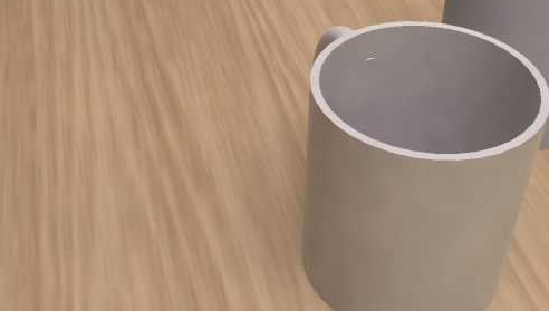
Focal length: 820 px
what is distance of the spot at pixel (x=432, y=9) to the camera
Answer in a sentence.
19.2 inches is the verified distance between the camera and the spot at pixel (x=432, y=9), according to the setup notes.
Measured from the camera, the spot at pixel (x=432, y=9) is 19.2 inches away.
